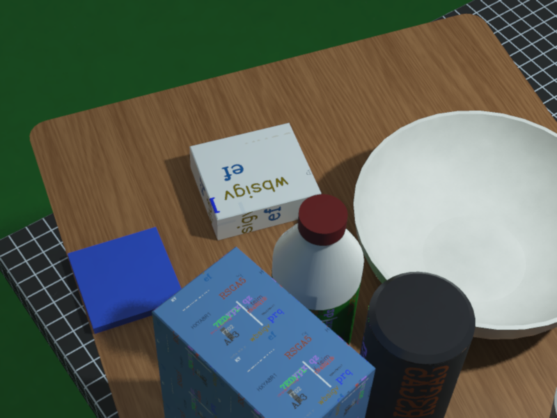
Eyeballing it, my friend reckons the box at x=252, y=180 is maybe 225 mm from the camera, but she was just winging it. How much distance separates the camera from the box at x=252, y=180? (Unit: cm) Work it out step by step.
Actual size ≈ 8.7 cm
Opposite edges: (200, 194), (308, 166)
Size in the image = √((308 - 200)² + (194 - 166)²) = 112 px
Focal length ≈ 1060 px
Depth = focal length × actual size / size in the image = 1060 × 8.7 / 112 = 82.3 cm
